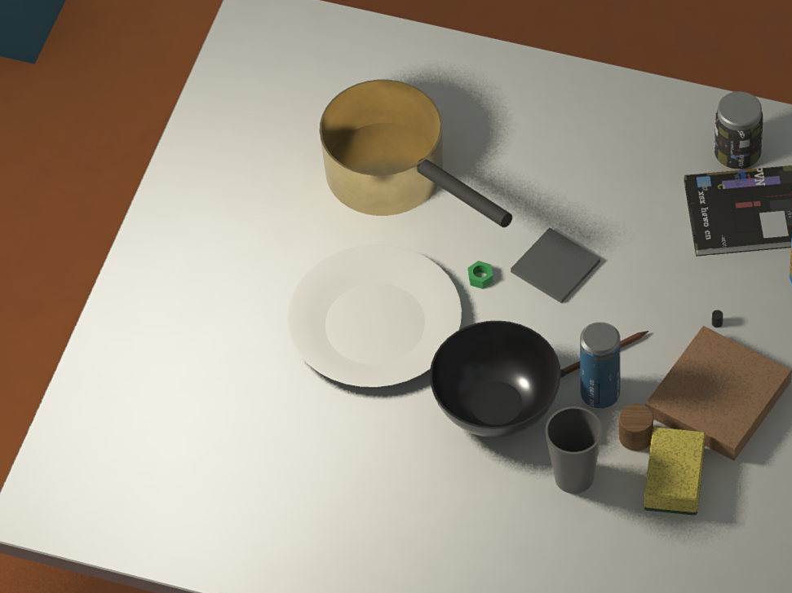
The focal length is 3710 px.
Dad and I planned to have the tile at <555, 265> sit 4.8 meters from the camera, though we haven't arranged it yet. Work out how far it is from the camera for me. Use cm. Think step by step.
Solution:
Real size ≈ 8.9 cm
Opposite edges: (529, 249), (582, 281)
Apparent size = √((582 − 529)² + (281 − 249)²) = 62 px
Depth = focal length × real size / apparent size = 3710 × 8.9 / 62 = 532.6 cm
